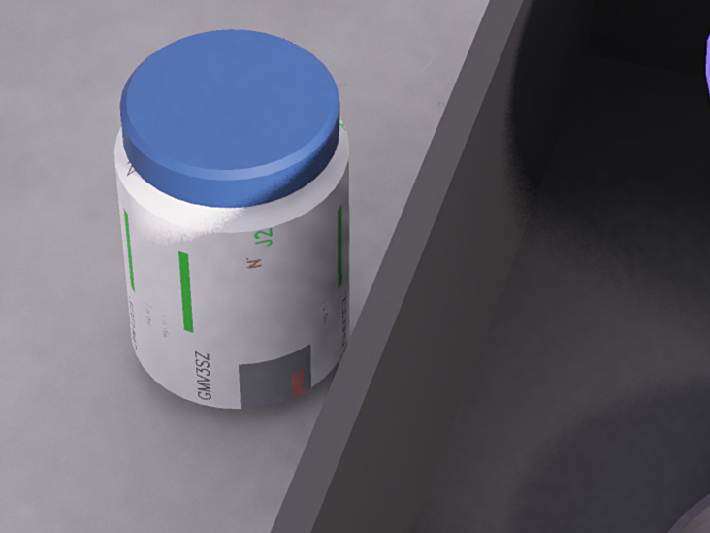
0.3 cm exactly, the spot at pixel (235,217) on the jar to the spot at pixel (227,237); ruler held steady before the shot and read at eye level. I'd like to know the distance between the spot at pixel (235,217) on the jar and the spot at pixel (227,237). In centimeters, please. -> 0.3
